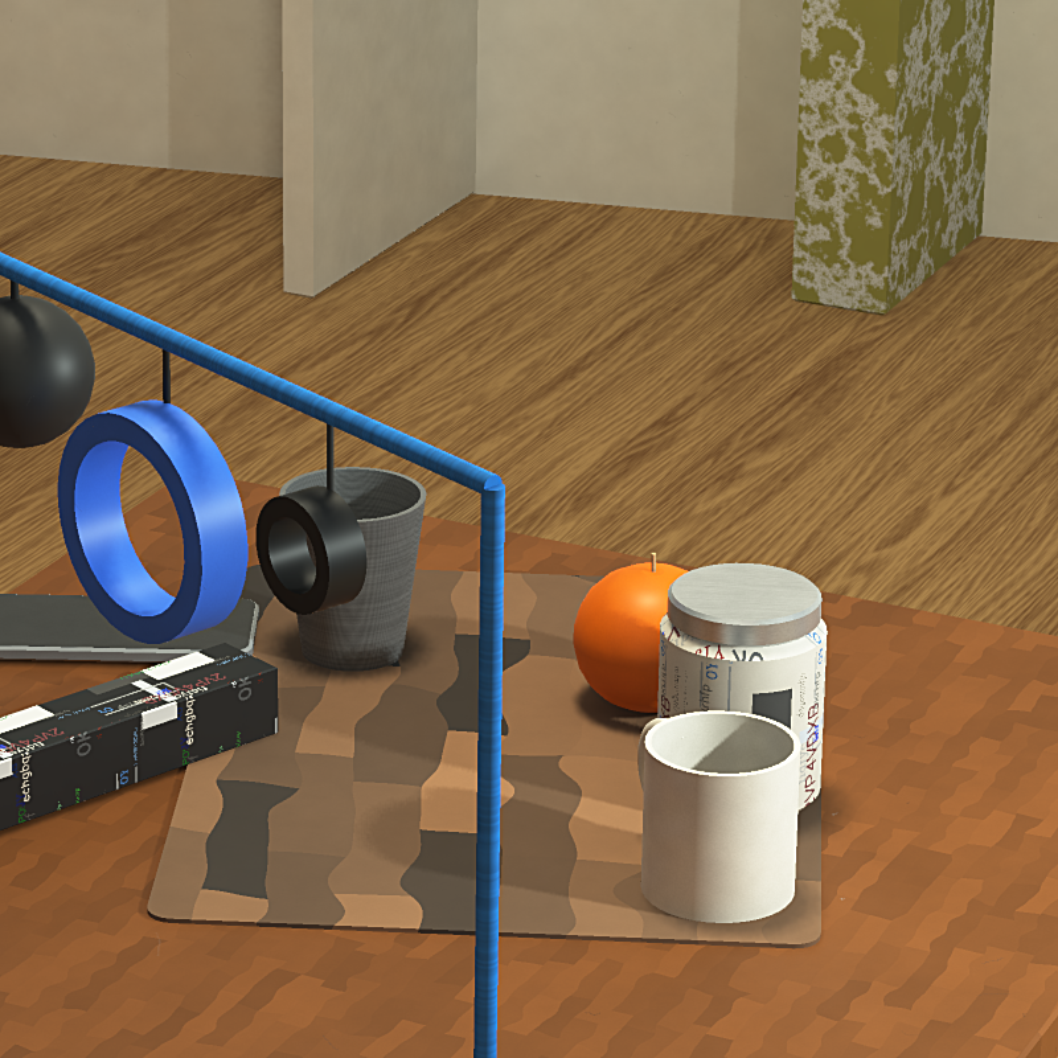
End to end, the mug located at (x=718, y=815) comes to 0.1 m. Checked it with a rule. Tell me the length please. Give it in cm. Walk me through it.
True size ≈ 10.0 cm, as given
Answer: 10.0 cm
